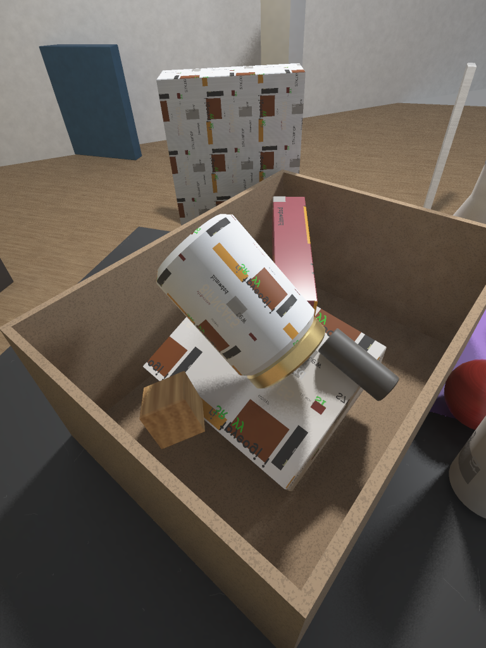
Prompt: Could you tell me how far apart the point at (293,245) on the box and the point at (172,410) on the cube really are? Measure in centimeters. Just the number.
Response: 21.2

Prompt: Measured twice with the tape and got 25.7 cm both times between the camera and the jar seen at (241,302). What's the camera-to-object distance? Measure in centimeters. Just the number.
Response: 25.7

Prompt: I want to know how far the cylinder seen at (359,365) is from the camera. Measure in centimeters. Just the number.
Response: 31.1

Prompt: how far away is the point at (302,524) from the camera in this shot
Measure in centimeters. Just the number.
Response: 32.7

